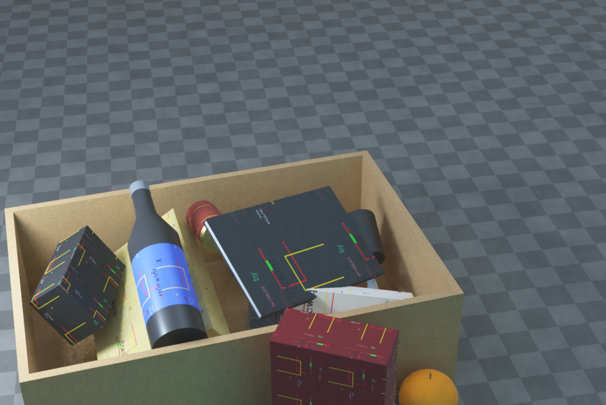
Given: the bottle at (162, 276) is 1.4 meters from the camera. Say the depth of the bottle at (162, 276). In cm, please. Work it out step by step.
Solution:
Distance ≈ 140.0 cm (your figure)
So the depth is 140.0 cm.
